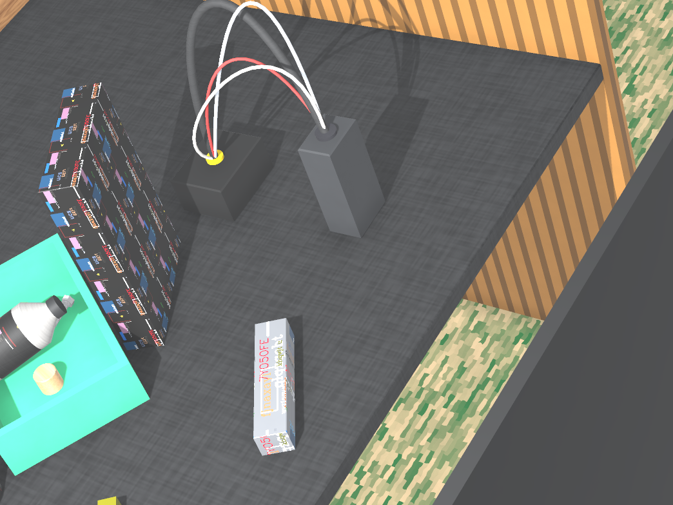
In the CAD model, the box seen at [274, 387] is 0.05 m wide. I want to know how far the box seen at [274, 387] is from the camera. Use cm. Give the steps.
True size ≈ 5.0 cm (from the question)
Edge pixels: (254, 386), (294, 386)
Size in the image = 294 − 254 = 40 px
Focal length ≈ 1600 px
Depth = focal length × true size ÷ size in the image = 1600 × 5.0 ÷ 40 = 200.0 cm
